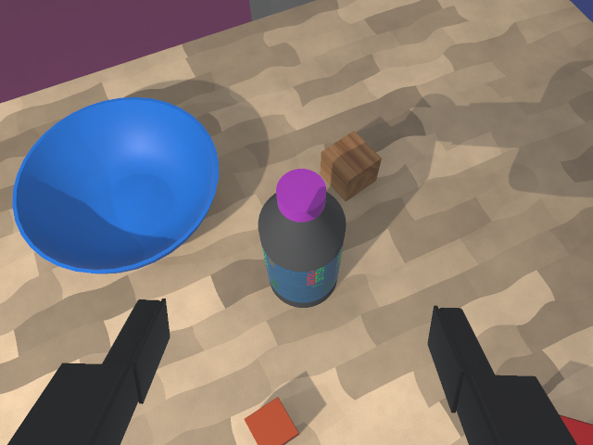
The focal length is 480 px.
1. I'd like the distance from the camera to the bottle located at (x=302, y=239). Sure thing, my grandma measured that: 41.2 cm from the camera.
41.2 cm
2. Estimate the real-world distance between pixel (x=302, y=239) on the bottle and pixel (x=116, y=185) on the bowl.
32.6 cm
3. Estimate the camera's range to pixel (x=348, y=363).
52.3 cm
